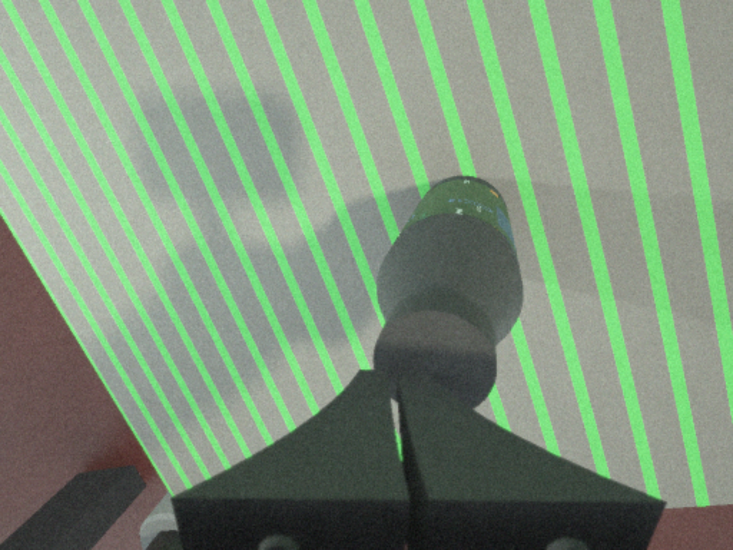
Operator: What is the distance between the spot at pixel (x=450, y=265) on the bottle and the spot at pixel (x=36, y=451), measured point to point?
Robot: Estimated: 2.077 meters.
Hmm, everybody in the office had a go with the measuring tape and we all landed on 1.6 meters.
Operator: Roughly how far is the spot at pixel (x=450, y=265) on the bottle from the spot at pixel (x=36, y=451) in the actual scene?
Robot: It comes to 1.6 meters.
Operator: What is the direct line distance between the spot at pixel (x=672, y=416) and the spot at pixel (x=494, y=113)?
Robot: Straight line: 0.15 meters.
